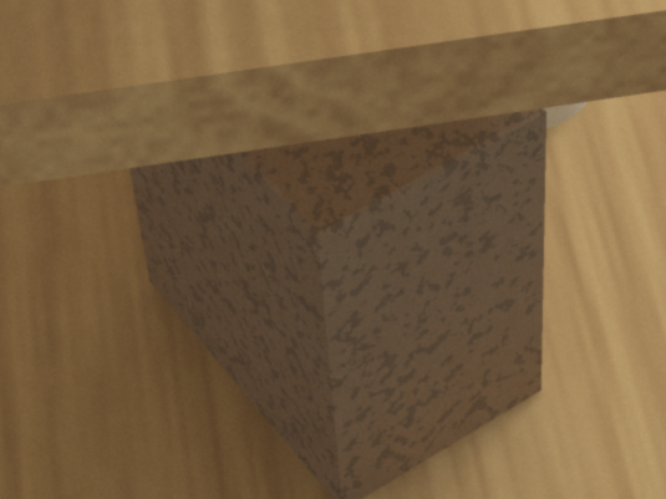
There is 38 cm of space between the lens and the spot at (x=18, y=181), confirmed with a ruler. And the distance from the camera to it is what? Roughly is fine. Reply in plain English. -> No need to estimate: it's 38 cm.
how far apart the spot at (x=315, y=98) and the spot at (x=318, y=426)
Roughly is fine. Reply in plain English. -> I get 18 cm.
